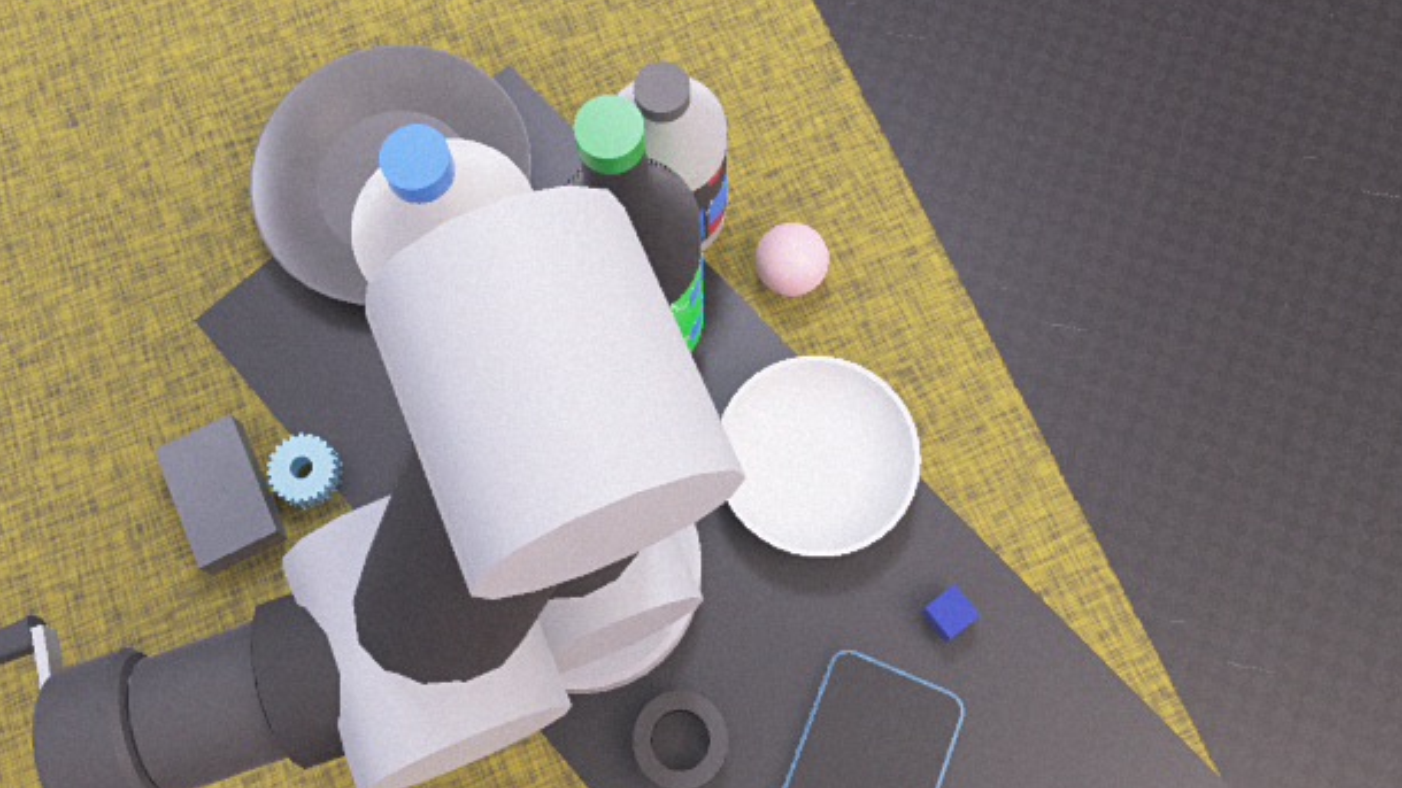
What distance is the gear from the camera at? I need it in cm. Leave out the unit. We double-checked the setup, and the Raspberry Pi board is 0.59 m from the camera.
91.5
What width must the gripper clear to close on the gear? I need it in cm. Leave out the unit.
4.3
